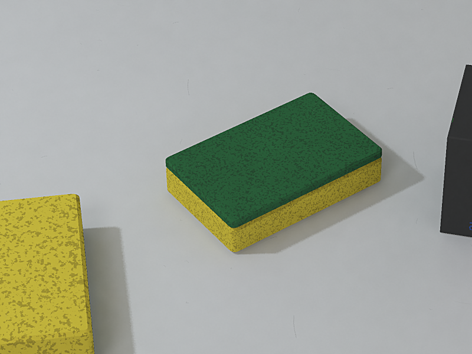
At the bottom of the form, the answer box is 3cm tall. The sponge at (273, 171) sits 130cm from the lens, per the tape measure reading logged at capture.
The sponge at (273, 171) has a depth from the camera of 130cm.
